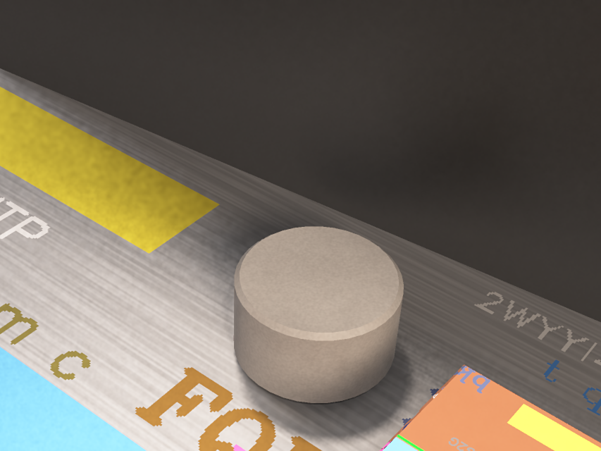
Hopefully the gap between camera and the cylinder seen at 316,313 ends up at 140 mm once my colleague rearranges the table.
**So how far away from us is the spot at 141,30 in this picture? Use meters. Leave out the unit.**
0.328

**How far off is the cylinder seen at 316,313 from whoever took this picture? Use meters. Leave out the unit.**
0.25

